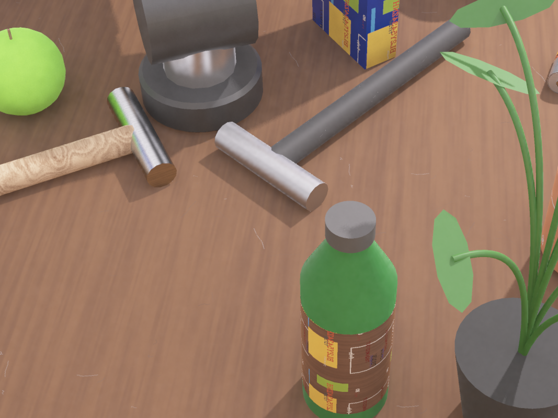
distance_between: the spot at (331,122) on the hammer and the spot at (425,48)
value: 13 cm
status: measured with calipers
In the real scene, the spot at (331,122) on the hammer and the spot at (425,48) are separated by 13 cm, point to point.
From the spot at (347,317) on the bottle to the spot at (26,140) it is 41.1 cm.
